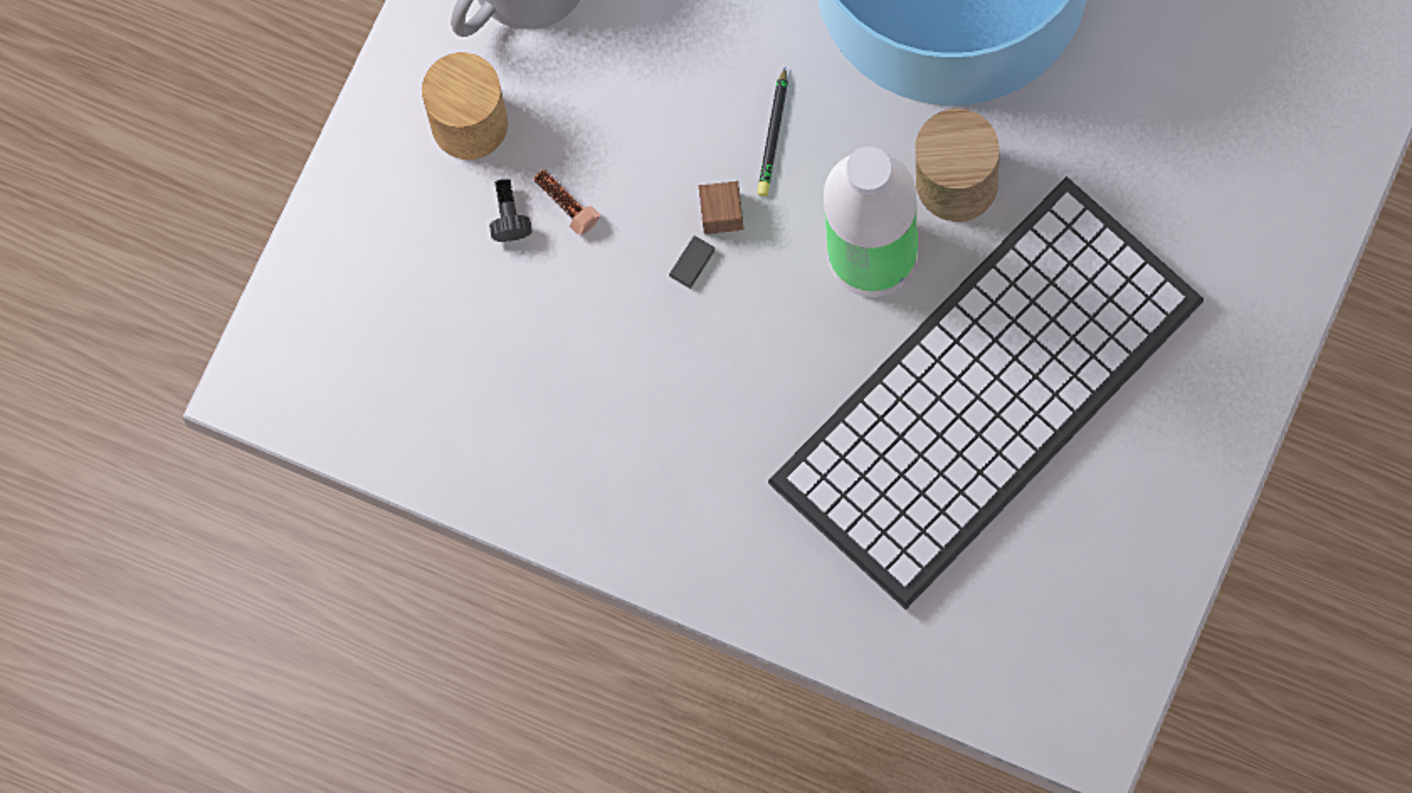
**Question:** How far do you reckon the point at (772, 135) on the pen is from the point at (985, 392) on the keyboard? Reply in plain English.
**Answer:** Somewhere around 0.24 m.

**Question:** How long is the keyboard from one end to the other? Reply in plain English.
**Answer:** It comes to about 0.3 m.

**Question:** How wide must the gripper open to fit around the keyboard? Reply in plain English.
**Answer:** Around 0.13 m across.

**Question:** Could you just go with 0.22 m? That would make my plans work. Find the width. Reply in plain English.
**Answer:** 0.13 m

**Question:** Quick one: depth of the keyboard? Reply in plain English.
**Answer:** About 4.04 m.

